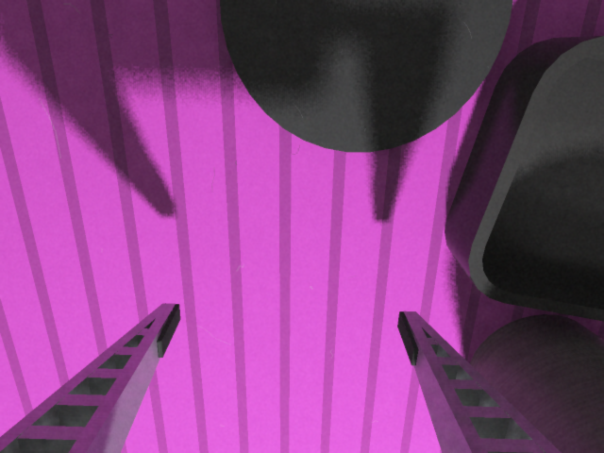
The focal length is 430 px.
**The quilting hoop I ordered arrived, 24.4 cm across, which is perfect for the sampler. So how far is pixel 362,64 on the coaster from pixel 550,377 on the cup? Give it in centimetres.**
12.4 cm

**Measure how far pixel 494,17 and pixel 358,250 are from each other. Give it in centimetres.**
9.1 cm

